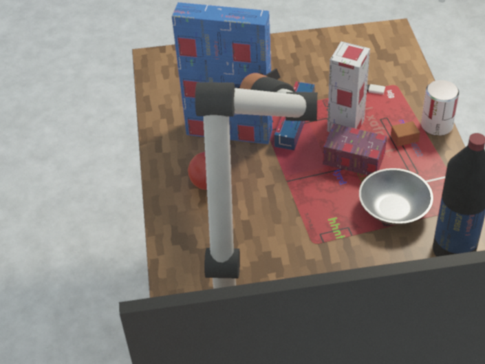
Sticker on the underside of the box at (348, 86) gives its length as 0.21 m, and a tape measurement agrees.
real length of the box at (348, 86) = 0.21 m
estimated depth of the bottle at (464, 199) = 1.72 m
